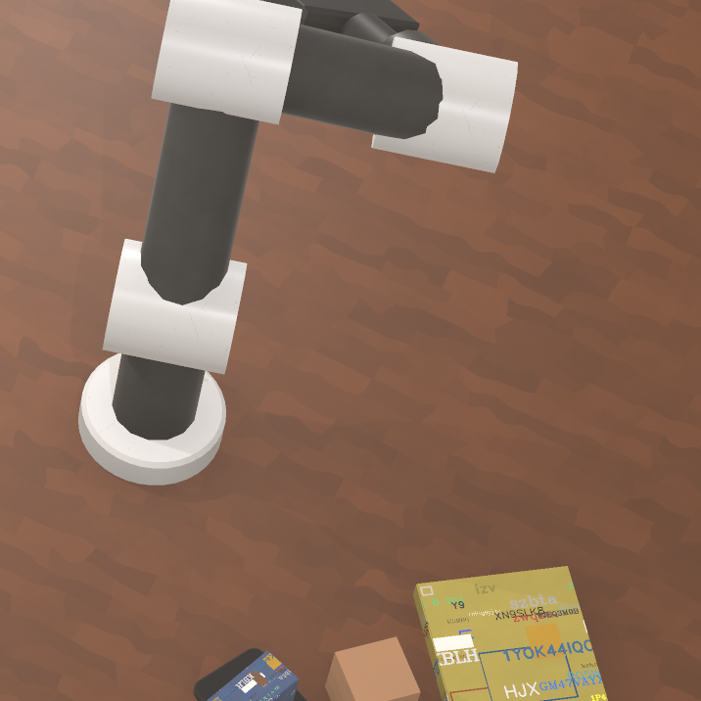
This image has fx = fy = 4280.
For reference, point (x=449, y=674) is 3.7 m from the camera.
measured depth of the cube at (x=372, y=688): 3.63 m
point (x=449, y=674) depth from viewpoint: 3.7 m
